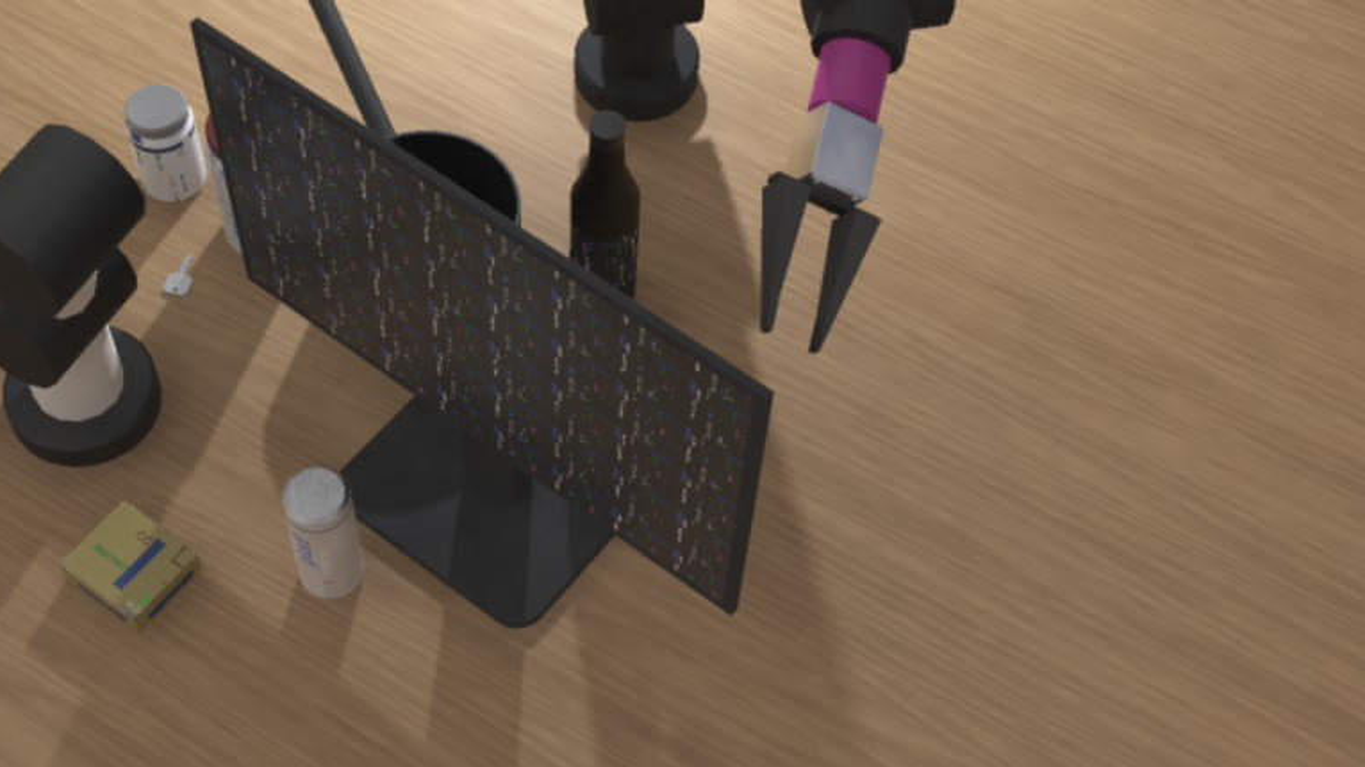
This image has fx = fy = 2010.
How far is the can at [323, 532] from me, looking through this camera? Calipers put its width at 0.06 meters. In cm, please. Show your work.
Physical size: about 6.0 cm (your figure)
Edge pixels: (291, 540), (355, 525)
Apparent size = sqrt((355 - 291)^2 + (540 - 525)^2) = 66 px
Depth = focal length * physical size / apparent size = 2010 * 6.0 / 66 = 182.7 cm
